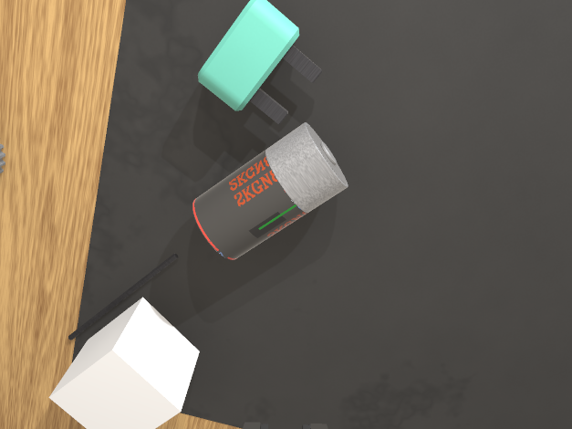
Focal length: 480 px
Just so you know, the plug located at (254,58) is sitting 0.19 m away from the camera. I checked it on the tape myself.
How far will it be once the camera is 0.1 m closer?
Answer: 0.09 m.
